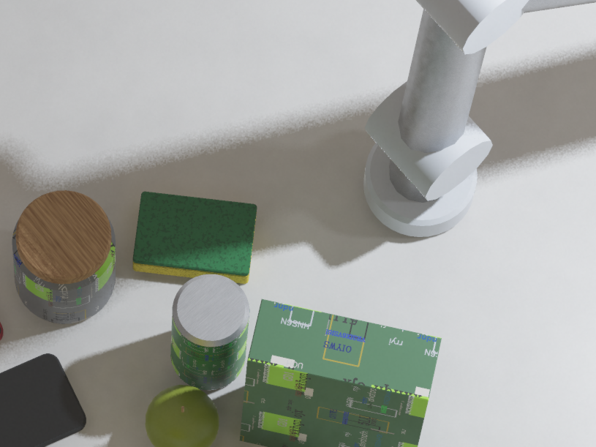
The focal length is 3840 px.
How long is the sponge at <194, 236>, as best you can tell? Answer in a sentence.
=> It's about 0.1 m long.
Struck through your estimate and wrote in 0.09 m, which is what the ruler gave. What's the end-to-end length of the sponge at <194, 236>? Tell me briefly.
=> 0.09 m end to end.
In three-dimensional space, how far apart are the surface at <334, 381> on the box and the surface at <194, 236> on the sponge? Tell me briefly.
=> 0.25 m
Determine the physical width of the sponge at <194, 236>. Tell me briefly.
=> 0.06 m wide.
